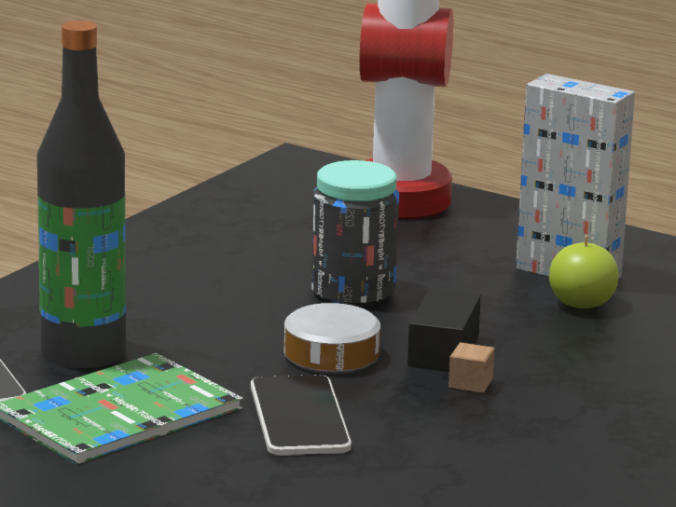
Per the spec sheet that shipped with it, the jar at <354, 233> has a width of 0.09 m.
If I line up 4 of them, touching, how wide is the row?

0.36 m.

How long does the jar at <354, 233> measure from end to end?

0.15 m.

